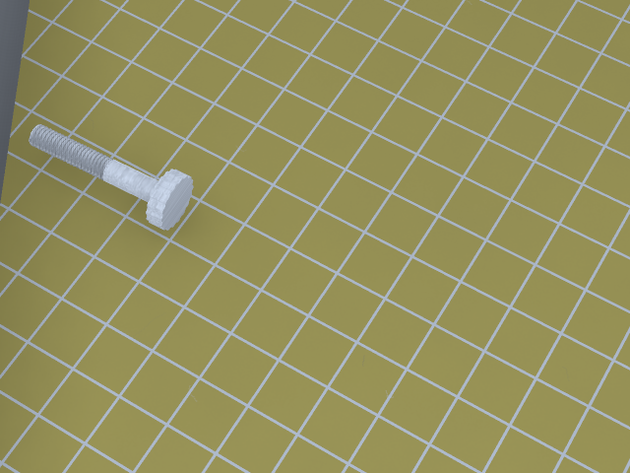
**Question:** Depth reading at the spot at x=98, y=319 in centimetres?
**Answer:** Its depth is about 38.8 cm.

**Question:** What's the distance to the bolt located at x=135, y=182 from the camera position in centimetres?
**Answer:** 39.8 cm from the camera.

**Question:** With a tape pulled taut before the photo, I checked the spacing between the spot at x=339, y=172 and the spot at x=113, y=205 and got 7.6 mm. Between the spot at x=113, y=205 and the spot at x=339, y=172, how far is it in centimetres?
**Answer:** That 7.6 mm doesn't fit this picture. I'd estimate 7.6 cm.

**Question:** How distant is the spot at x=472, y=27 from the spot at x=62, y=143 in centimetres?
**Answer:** It comes to 15.1 cm.

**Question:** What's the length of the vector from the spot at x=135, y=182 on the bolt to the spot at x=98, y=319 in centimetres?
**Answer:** Estimated: 4.5 cm.

